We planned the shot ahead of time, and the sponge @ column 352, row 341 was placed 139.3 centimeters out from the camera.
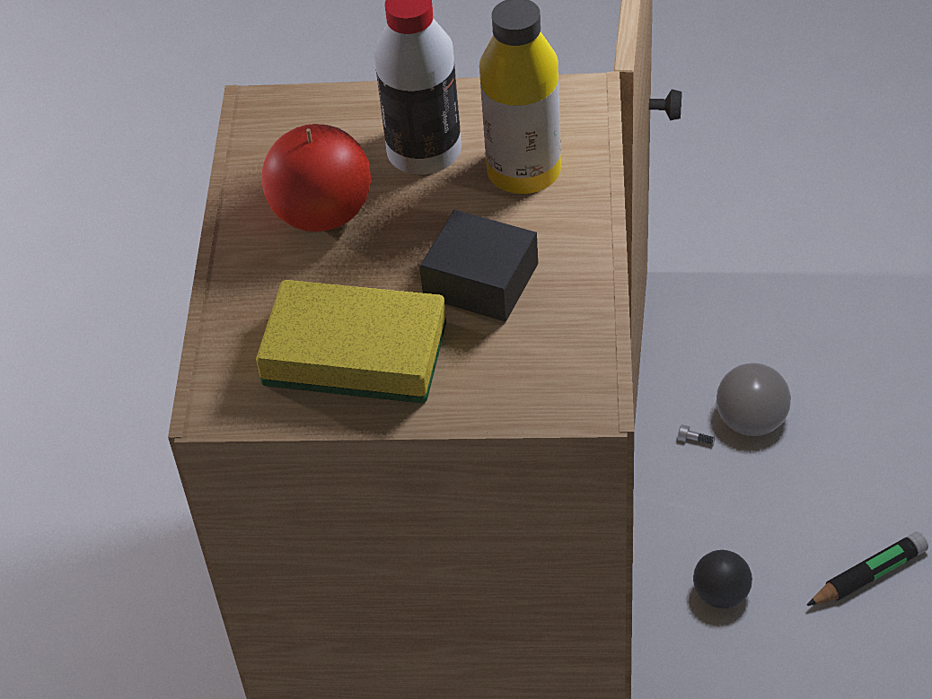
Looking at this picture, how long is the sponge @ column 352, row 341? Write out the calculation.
Distance from the camera ≈ 139.3 cm (as stated)
Edge pixels: (265, 330), (439, 350)
Apparent span = sqrt((439 - 265)^2 + (350 - 330)^2) = 175 px
Focal length ≈ 1860 px
Actual span = distance from the camera * apparent span / focal length = 139.3 * 175 / 1860 = 13.1 cm
